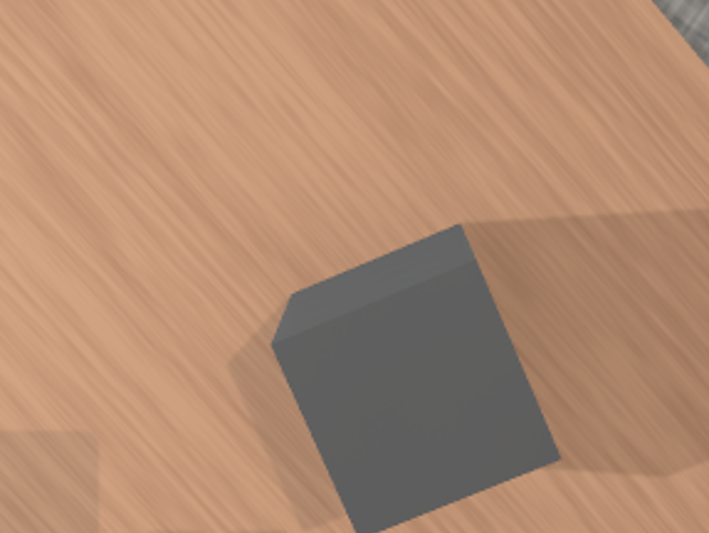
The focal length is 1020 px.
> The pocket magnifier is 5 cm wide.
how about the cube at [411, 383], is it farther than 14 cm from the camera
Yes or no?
Yes
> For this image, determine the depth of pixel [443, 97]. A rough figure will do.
The z-distance from the camera to pixel [443, 97] is 26 cm.
